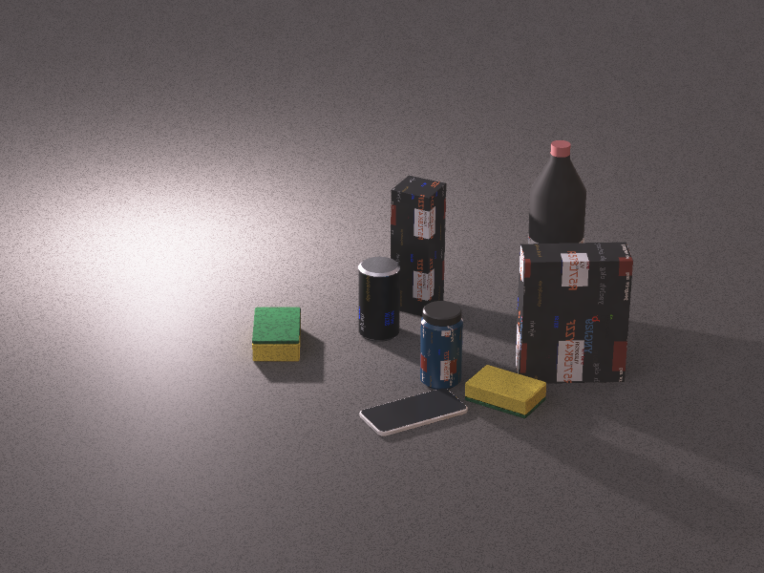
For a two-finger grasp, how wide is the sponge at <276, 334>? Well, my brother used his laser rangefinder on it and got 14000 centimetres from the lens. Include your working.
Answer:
14000 centimetres can't be right, so I'll go by the picture.
Depth: about 312.9 cm
Opposite edges: (253, 334), (300, 334)
Span in pixels = 300 - 253 = 47 px
Focal length: about 2010 px
True span = depth * span in pixels / focal length = 312.9 * 47 / 2010 = 7.3 cm
